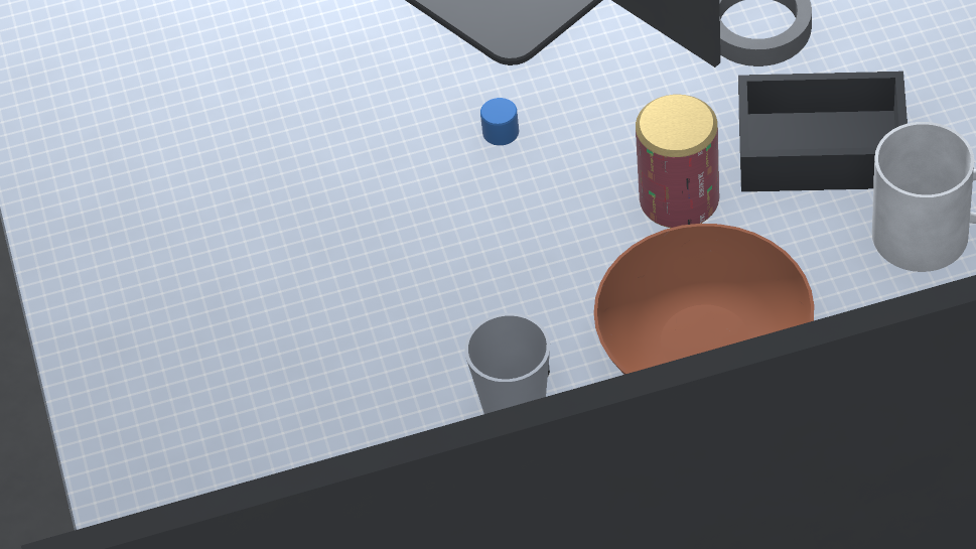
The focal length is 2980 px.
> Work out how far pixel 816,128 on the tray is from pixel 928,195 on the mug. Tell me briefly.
Roughly 0.22 m in a straight line.
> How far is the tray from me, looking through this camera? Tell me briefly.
Approximately 2.8 m.
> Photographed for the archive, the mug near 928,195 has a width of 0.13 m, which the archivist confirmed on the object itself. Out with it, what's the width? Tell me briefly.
0.13 m, going by the figure you gave.
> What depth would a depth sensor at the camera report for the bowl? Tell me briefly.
It's 2.76 m away.
